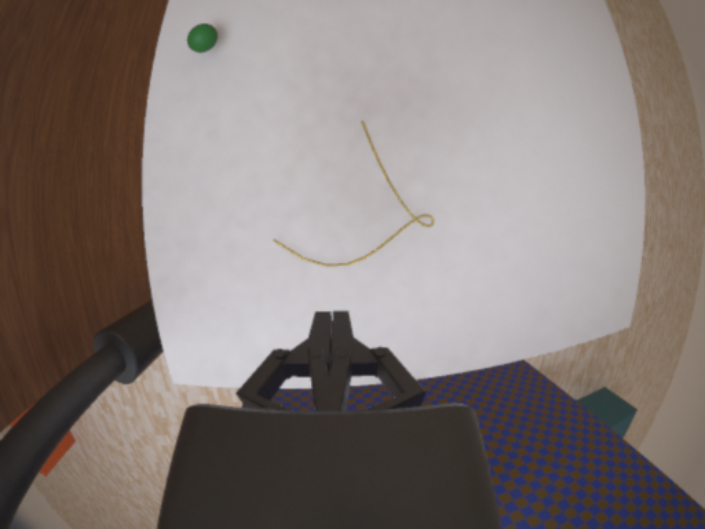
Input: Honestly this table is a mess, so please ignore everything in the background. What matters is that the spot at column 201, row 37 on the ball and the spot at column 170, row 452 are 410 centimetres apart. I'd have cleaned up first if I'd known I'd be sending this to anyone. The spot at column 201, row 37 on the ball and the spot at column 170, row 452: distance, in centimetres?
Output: 410 centimetres
